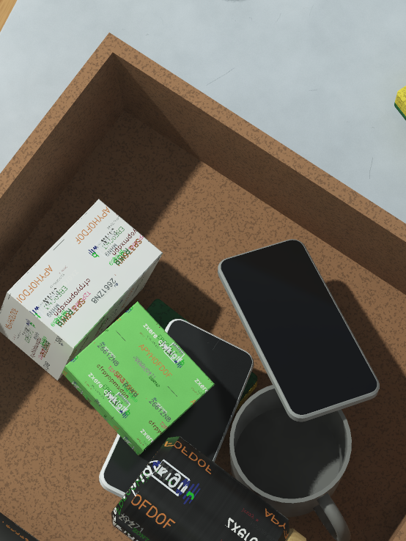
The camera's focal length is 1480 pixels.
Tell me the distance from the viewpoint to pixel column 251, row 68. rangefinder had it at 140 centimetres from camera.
140 centimetres
